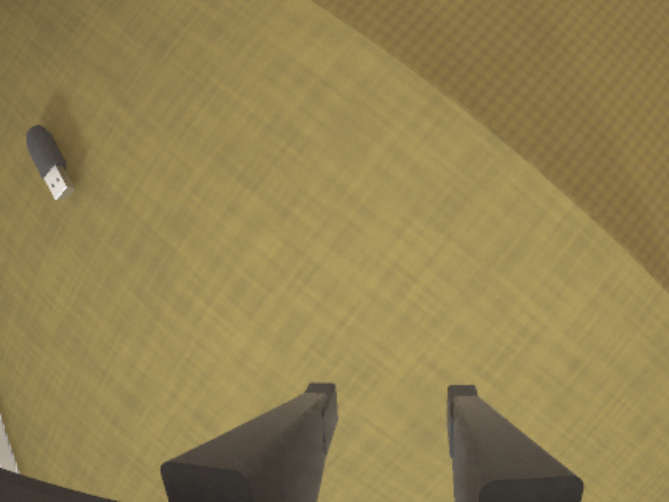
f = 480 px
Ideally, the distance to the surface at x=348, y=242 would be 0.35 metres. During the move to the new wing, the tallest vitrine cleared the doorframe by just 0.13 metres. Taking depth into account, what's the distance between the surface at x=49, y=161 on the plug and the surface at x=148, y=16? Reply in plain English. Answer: As the crow flies, the surface at x=49, y=161 on the plug to the surface at x=148, y=16 is 0.07 metres.
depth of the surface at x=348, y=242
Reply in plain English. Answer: The depth of the surface at x=348, y=242 is 0.17 metres.
